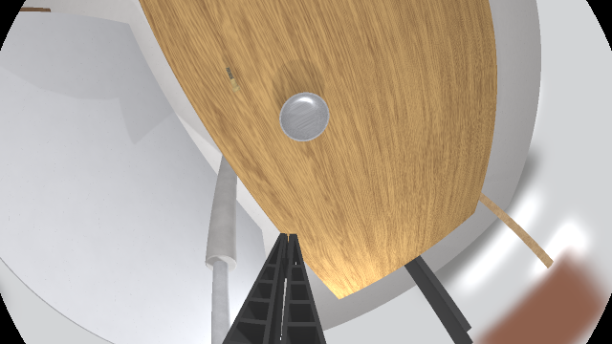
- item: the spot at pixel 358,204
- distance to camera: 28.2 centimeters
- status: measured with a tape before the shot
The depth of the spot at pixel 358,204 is 28.2 centimeters.
